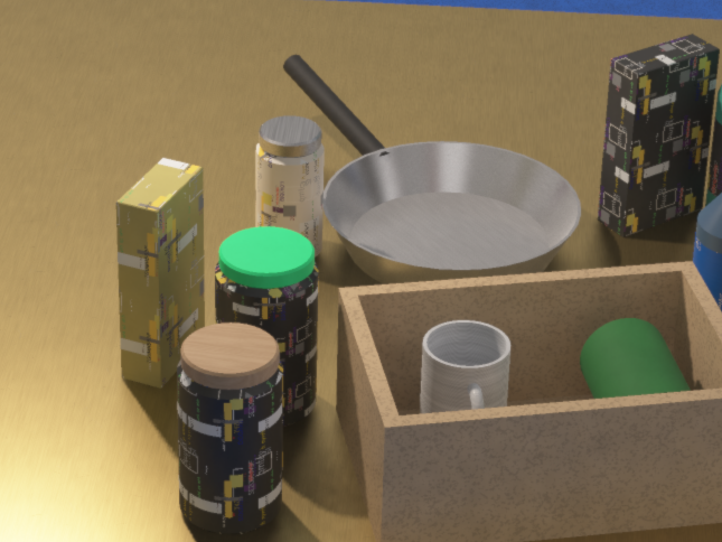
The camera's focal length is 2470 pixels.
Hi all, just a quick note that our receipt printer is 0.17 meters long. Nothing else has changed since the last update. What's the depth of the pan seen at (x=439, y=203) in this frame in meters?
Approx. 2.36 meters
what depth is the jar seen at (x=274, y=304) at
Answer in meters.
Approx. 1.97 meters
